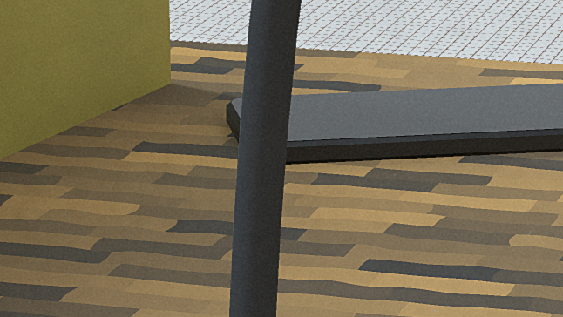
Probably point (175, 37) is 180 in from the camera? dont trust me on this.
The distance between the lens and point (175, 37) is 159.2 in.
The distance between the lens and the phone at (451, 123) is 40.2 in.
